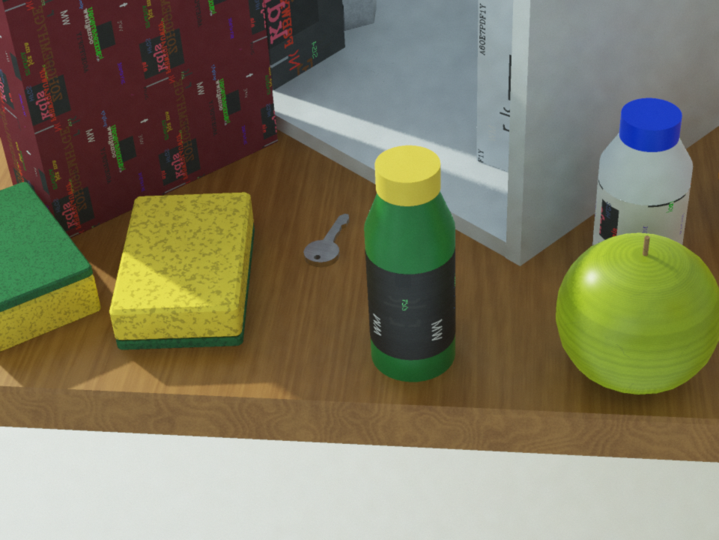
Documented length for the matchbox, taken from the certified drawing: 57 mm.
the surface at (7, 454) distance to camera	1741 mm.
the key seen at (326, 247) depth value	734 mm.
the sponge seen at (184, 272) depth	685 mm.
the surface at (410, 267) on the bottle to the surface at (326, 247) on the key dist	136 mm.
